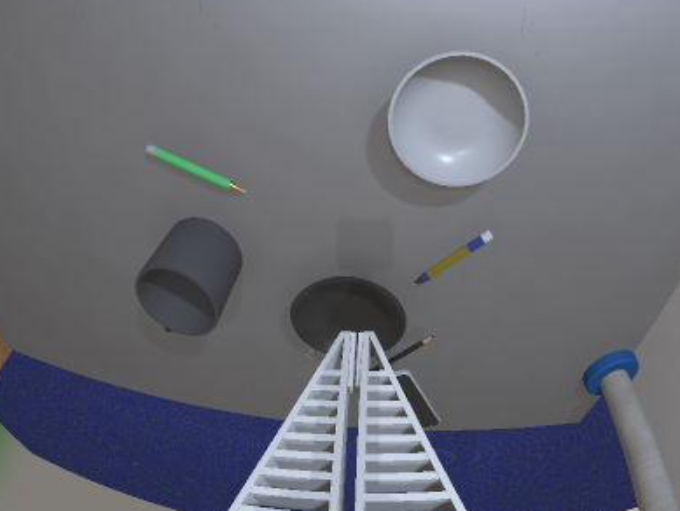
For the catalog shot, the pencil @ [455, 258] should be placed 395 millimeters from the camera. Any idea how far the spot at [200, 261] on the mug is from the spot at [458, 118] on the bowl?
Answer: About 251 millimeters.
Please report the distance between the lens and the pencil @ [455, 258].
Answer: About 364 millimeters.
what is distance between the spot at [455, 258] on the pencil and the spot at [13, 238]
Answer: About 597 millimeters.
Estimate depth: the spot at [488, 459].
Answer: About 2085 millimeters.
